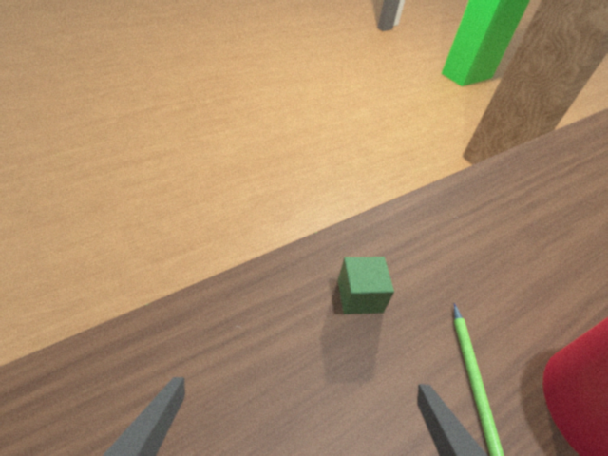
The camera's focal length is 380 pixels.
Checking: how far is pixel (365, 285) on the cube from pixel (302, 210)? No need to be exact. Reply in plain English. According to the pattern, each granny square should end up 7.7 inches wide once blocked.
Around 42 inches, point to point.

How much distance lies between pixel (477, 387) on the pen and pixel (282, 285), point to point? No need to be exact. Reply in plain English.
Straight line: 6 inches.

